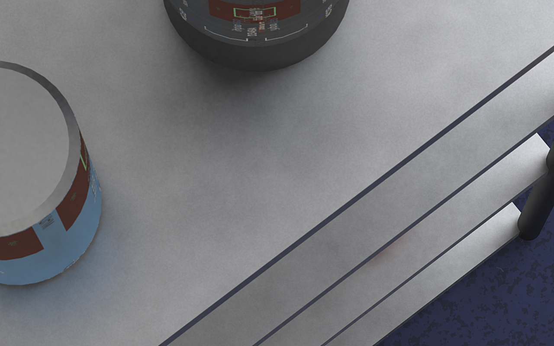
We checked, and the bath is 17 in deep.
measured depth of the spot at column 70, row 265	39 in
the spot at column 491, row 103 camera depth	47.1 in
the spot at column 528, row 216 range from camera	59.2 in
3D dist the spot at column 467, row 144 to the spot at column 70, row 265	11.2 in
